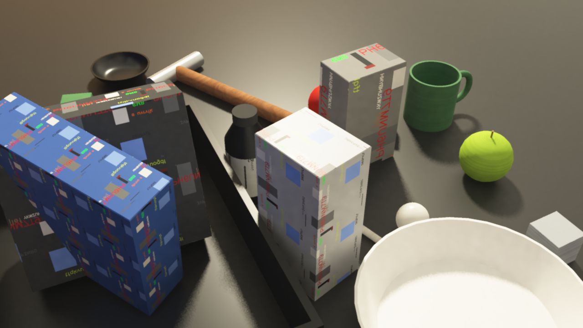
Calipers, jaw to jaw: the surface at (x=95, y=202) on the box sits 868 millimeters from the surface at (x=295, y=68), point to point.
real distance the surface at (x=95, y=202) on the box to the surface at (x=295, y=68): 868 millimeters
